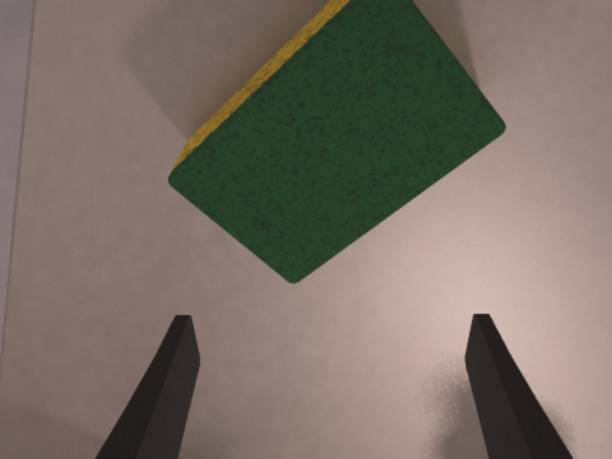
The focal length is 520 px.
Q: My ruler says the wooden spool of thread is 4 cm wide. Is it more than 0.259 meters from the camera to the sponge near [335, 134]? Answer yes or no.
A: no
